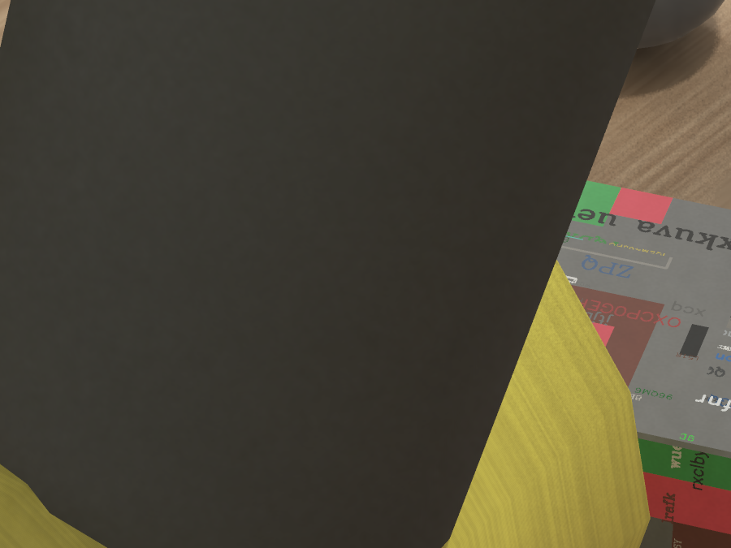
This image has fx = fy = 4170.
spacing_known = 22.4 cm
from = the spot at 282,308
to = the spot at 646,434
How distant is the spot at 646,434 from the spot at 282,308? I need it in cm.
22.4 cm
